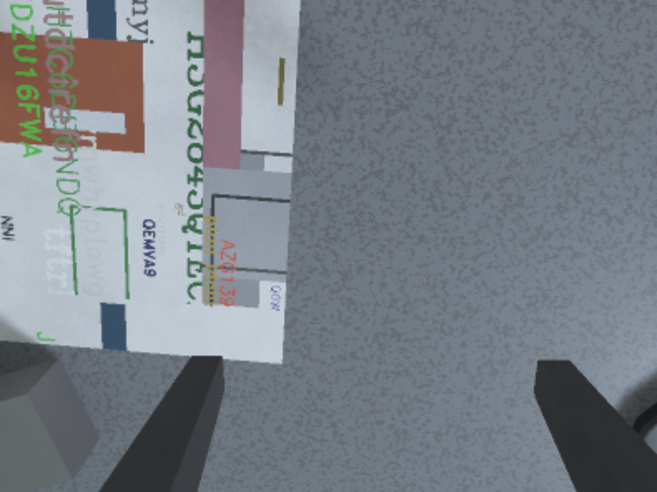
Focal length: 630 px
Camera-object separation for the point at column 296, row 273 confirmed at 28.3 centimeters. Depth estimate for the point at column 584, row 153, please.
25.7 centimeters
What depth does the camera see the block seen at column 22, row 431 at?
28.3 centimeters
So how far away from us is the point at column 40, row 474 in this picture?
29.1 centimeters
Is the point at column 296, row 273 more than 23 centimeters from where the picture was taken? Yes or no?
yes
